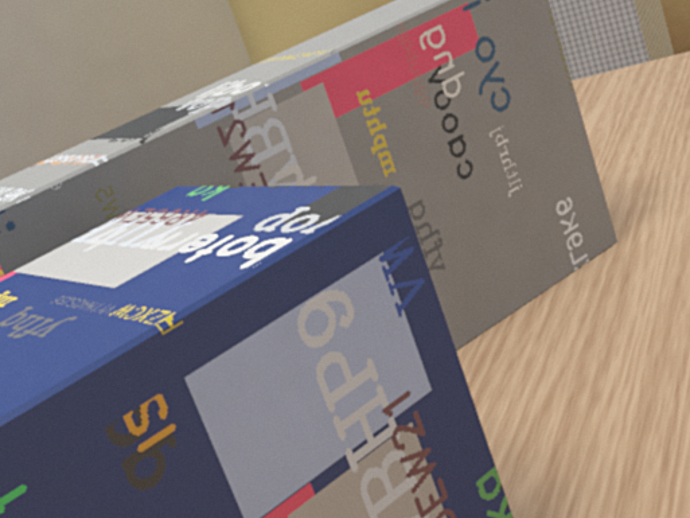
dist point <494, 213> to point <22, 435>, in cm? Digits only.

18

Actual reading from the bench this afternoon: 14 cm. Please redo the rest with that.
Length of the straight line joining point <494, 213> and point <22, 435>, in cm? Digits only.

14

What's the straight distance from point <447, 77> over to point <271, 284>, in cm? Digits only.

11

